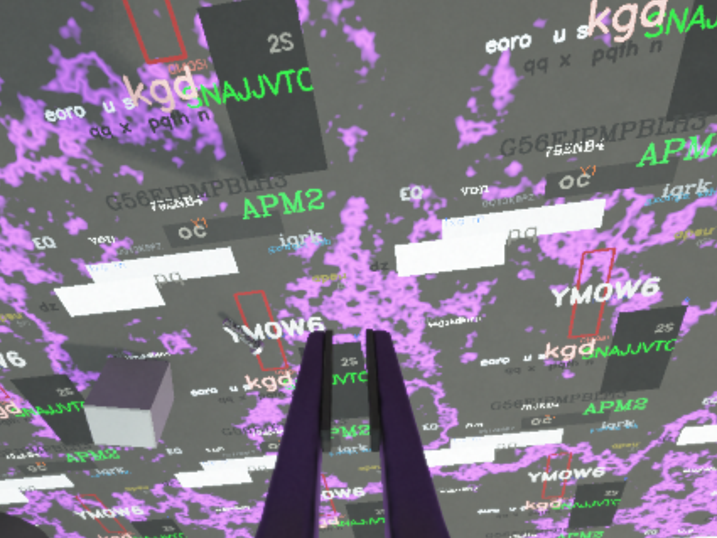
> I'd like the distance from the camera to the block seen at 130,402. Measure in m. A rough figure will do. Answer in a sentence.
The camera is 0.23 m from the block seen at 130,402.
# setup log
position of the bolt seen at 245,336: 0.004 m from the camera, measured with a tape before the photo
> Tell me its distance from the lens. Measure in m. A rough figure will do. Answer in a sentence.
It looks closer to 0.24 m, so I'd double-check that 0.004 m.
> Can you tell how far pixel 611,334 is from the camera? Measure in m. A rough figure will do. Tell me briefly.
About 0.25 m from the camera.
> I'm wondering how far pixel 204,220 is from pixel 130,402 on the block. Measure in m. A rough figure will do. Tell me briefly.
Close to 0.1 m.
